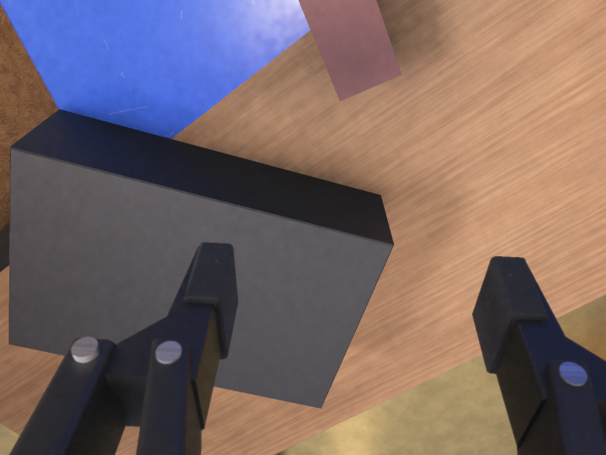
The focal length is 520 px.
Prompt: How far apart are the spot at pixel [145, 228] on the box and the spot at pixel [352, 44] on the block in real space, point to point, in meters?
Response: ~0.139 m.

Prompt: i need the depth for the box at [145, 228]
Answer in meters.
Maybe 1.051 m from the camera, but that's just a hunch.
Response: ~0.271 m.

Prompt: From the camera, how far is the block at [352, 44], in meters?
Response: ~0.25 m.

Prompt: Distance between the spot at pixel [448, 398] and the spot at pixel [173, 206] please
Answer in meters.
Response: ~1.302 m.

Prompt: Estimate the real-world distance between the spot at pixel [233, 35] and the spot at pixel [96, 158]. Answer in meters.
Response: ~0.096 m.

